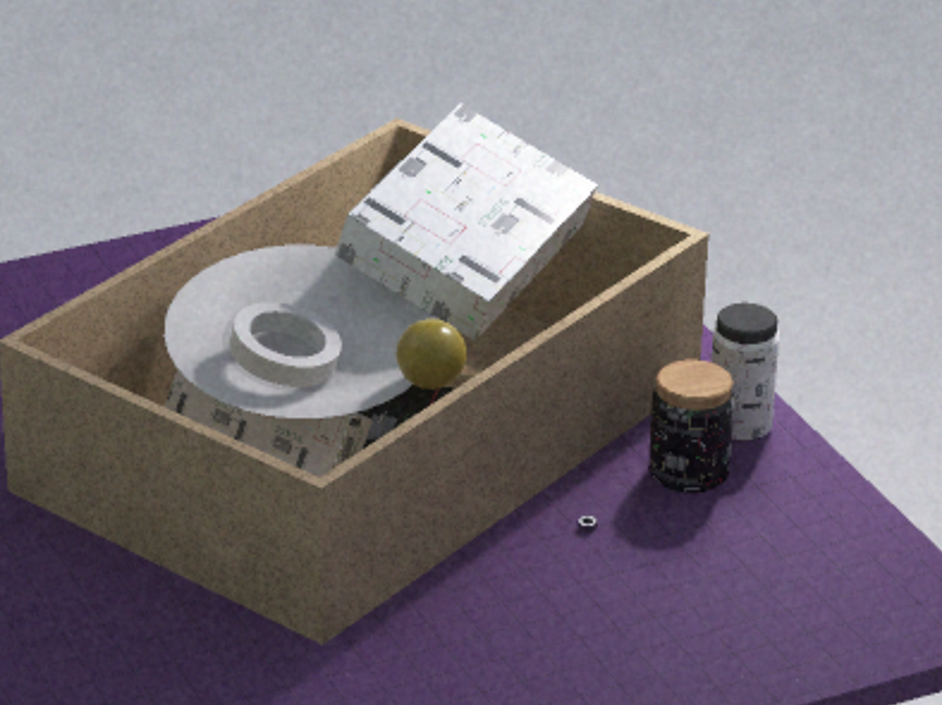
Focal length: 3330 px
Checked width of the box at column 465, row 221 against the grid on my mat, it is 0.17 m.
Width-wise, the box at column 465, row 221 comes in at 0.17 m.
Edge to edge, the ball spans 0.06 m.
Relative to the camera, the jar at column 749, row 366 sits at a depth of 3.16 m.
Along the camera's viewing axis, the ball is 3.04 m out.
